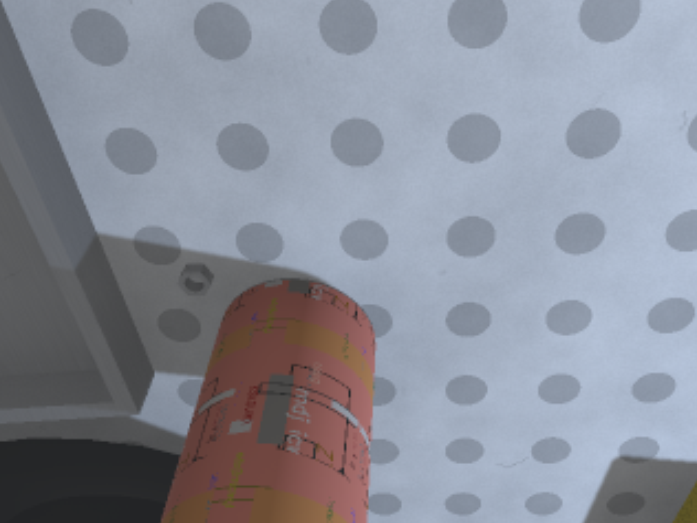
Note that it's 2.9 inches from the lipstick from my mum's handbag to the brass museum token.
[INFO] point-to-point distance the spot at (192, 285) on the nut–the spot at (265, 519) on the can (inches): 4
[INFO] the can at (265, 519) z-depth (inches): 6.6
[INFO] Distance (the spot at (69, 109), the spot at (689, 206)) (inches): 7.2
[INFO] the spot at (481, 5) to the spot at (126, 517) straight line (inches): 9.9
